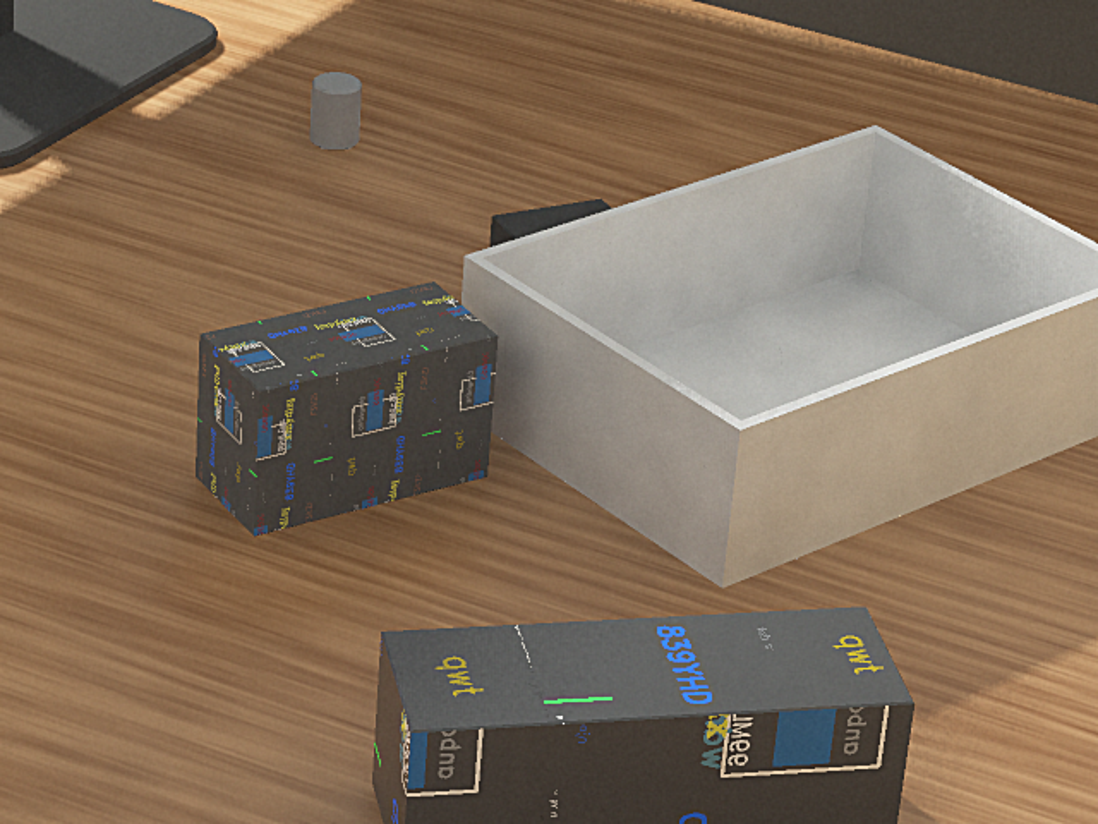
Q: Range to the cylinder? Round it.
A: Close to 1.9 m.
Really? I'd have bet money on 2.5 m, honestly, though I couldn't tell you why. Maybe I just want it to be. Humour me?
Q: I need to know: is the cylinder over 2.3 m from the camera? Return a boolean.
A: False
